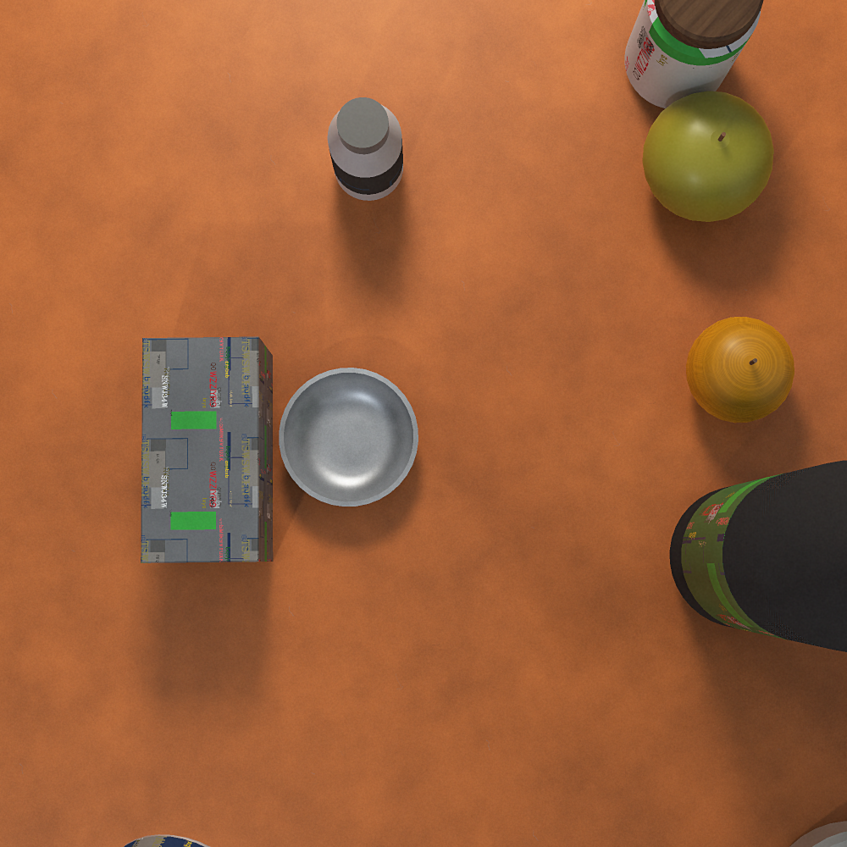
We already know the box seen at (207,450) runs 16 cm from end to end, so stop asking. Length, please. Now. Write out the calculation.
True span = 16.0 cm (your figure)
Answer: 16.0 cm
